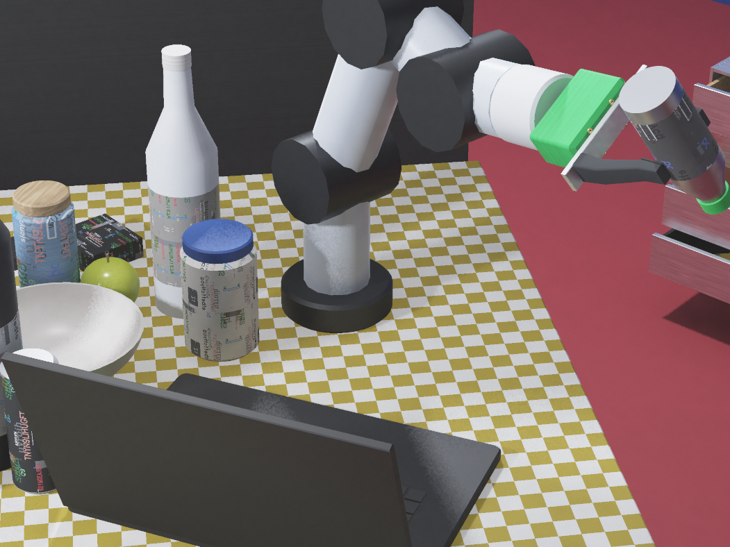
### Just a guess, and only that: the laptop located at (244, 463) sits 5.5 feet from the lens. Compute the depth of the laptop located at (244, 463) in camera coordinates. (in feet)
approx. 4.8 feet

